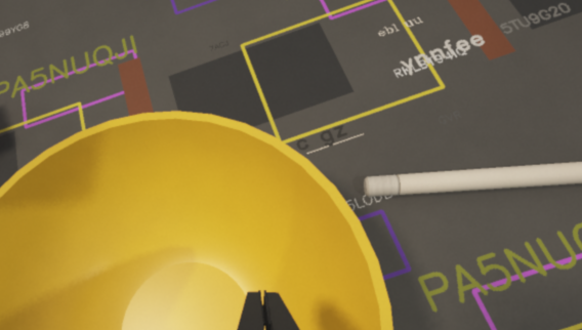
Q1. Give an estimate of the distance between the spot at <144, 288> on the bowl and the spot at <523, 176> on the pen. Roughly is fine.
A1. roughly 0.16 metres

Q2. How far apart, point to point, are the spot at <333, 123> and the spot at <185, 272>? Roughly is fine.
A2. roughly 0.1 metres

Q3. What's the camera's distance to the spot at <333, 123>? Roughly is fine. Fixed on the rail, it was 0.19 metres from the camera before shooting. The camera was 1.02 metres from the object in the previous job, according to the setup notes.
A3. 0.19 metres

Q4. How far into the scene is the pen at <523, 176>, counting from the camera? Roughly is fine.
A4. roughly 0.17 metres

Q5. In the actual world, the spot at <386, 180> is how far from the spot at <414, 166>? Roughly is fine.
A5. roughly 0.02 metres

